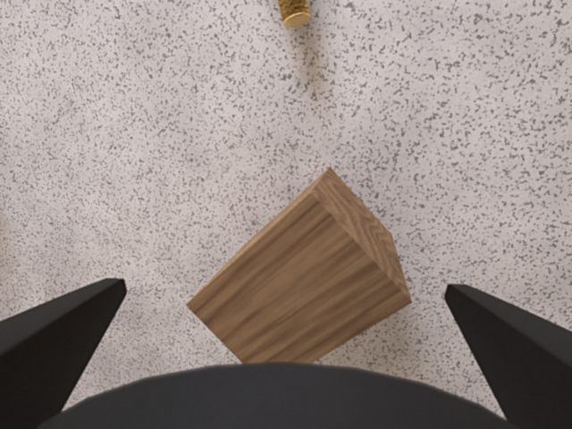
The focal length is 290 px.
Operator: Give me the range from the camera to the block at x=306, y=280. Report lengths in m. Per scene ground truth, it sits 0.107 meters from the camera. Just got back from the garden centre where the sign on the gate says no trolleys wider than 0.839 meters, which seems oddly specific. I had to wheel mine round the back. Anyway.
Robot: 0.107 meters
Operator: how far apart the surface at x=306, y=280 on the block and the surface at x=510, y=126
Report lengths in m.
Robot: 0.121 meters
